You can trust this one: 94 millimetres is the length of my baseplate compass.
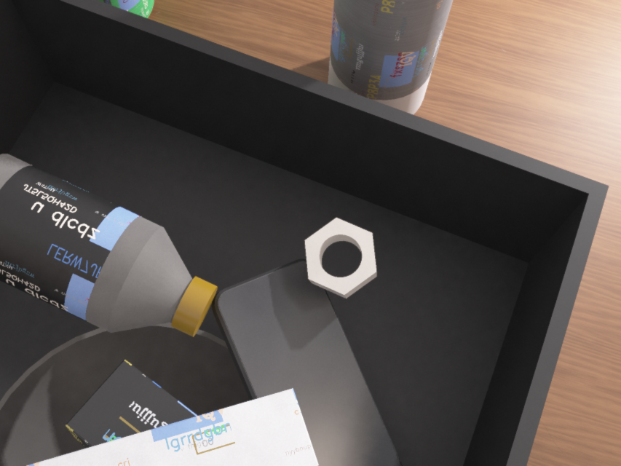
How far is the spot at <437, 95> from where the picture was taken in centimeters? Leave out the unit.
58.7
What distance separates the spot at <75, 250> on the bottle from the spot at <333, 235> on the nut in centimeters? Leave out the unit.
14.1
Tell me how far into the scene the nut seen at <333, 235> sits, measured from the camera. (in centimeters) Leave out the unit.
42.7
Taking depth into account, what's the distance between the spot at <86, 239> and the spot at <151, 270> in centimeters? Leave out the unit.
3.5
